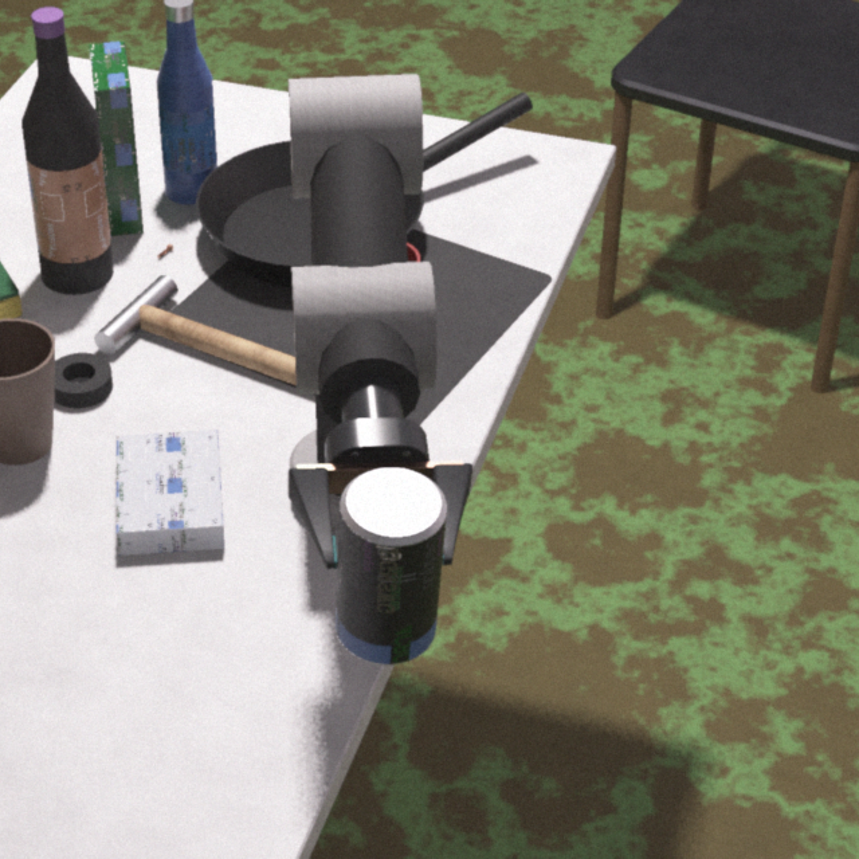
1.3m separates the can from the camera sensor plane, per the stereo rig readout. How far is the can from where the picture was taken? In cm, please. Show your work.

Depth = 130.0 cm (from the question)
Answer: 130.0 cm
